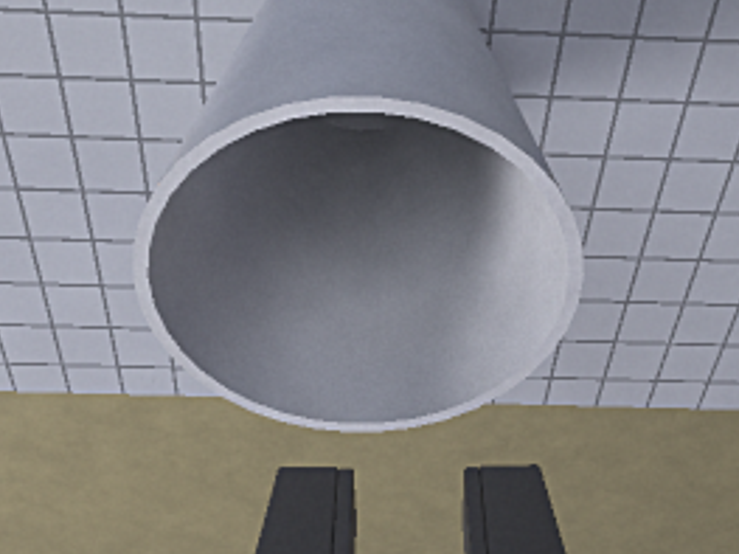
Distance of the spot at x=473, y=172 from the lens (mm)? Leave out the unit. 241
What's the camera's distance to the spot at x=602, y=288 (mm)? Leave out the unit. 330
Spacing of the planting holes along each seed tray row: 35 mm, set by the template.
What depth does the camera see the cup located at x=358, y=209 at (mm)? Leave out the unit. 257
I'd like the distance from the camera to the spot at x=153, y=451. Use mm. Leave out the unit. 1510
